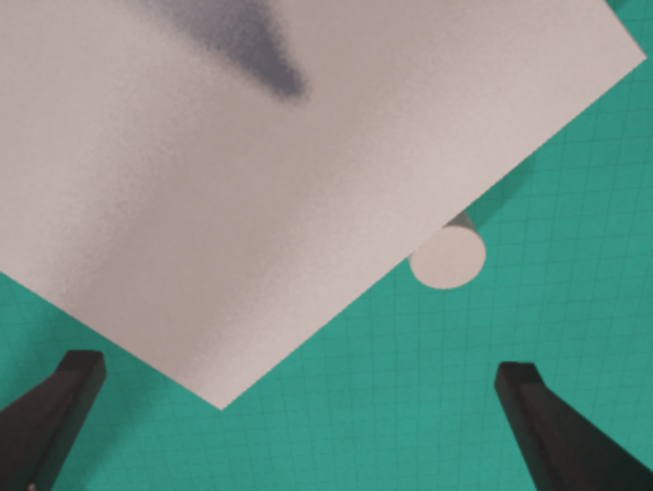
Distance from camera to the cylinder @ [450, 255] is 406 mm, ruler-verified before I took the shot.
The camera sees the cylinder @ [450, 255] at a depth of 406 mm.
